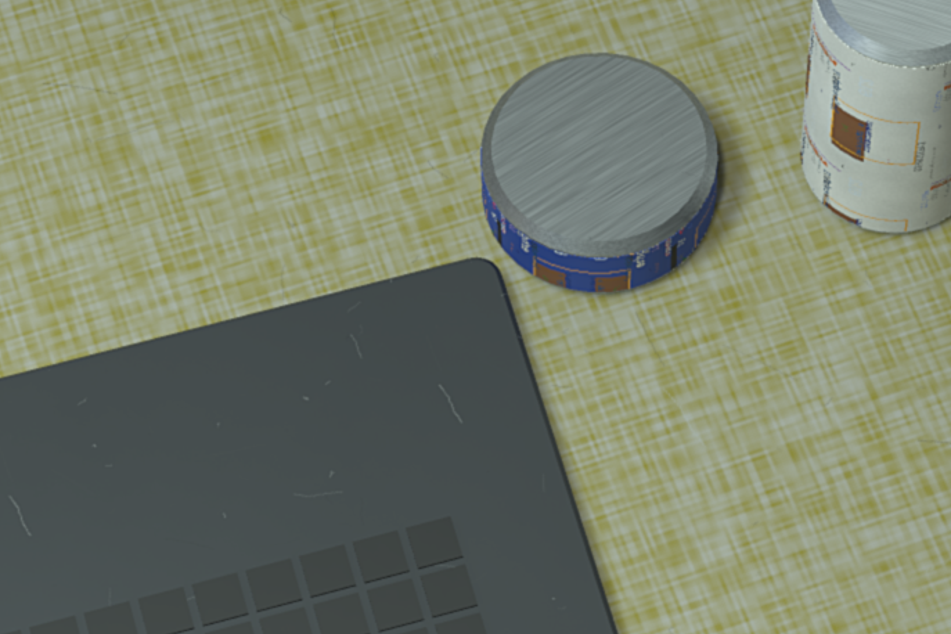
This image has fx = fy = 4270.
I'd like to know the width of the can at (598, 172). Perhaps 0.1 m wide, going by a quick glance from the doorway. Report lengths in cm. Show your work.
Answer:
Depth ≈ 151.9 cm
Edges: (481, 173), (716, 173)
Apparent span = 716 − 481 = 235 px
True span = depth × apparent span / focal length = 151.9 × 235 / 4270 = 8.4 cm
